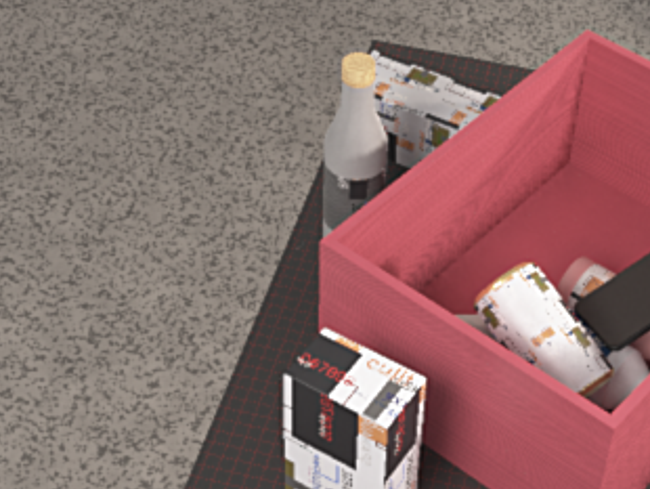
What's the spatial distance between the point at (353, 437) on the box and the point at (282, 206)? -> 1.49 meters.
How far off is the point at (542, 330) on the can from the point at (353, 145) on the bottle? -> 0.26 meters.
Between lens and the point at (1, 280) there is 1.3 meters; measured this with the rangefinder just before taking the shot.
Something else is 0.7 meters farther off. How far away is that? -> 2 meters.
